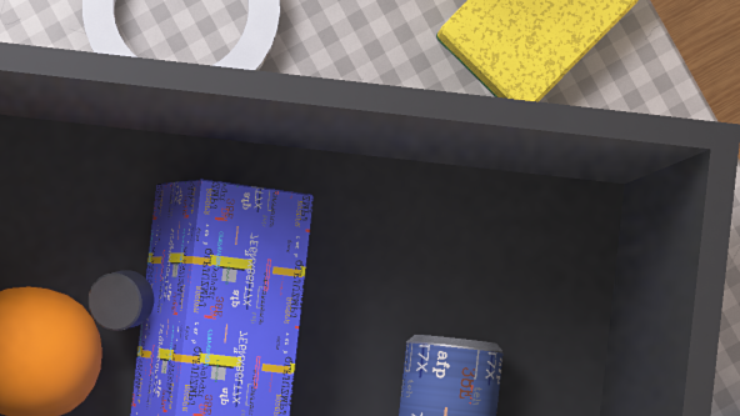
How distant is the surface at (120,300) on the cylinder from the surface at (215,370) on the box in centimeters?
roughly 7 centimetres

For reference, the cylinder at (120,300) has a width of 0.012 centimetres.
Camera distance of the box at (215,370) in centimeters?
roughly 118.3 centimetres

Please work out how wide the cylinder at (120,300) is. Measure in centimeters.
It looks closer to 3.5 centimetres, so I'd double-check that 0.012 centimetres.

